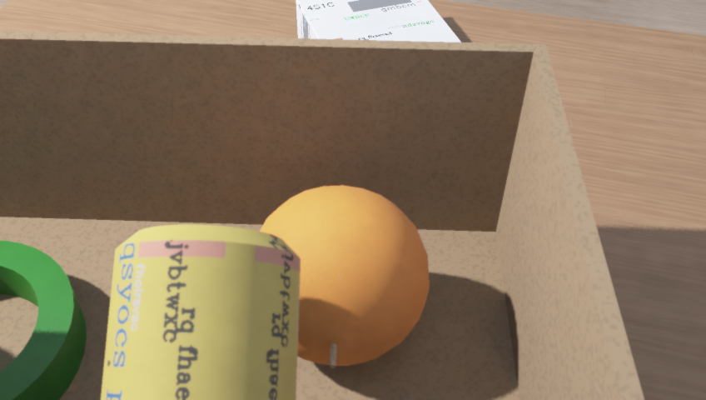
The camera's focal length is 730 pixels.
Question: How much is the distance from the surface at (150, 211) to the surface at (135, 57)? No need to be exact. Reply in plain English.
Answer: The Euclidean distance from the surface at (150, 211) to the surface at (135, 57) measures 10 cm.

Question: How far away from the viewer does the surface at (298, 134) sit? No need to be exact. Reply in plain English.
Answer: The depth of the surface at (298, 134) is 36 cm.

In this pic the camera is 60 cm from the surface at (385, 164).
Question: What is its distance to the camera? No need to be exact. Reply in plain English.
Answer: In camera coordinates, the surface at (385, 164) has a depth of 60 cm.

